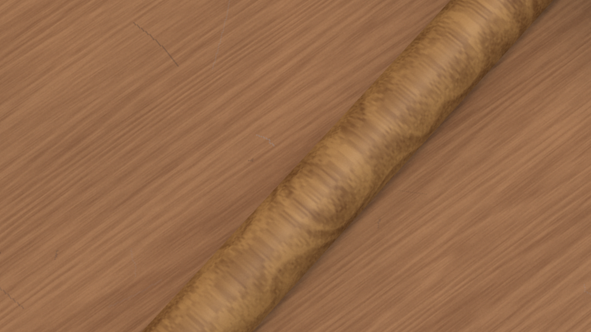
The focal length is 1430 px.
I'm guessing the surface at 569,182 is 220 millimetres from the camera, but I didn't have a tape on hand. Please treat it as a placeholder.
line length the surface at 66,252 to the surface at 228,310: 63 millimetres
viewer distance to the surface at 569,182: 456 millimetres
